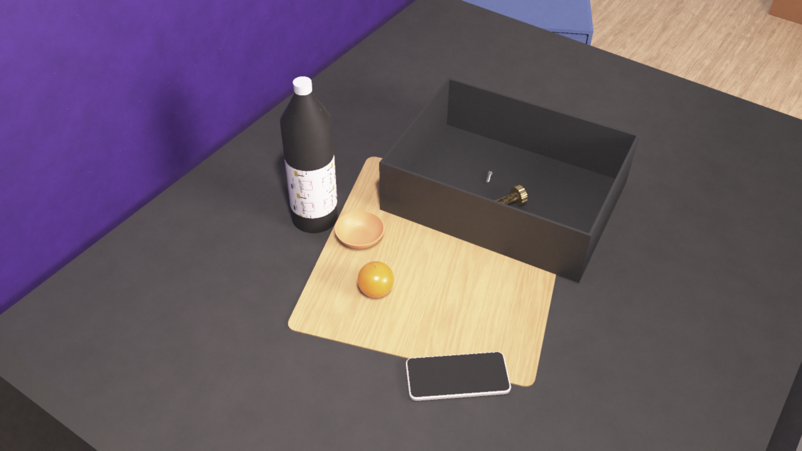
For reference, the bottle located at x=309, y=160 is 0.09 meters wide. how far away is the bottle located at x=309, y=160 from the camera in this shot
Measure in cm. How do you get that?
Real span = 9.0 cm (as stated)
Edges: (284, 156), (333, 153)
Span in pixels = √((333 − 284)² + (156 − 153)²) = 49 px
Focal length ≈ 800 px
Distance = focal length × real span / span in pixels = 800 × 9.0 / 49 = 146.9 cm
